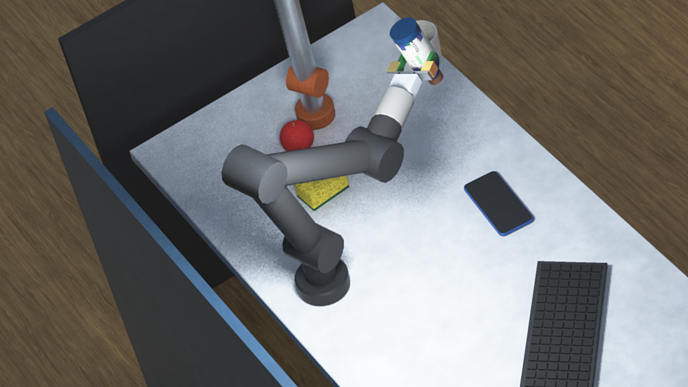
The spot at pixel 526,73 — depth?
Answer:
Maybe 17.9 feet.
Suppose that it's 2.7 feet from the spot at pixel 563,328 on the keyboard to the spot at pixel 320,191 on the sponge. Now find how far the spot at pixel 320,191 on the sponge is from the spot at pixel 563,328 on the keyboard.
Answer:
Using the given value, 2.7 feet.
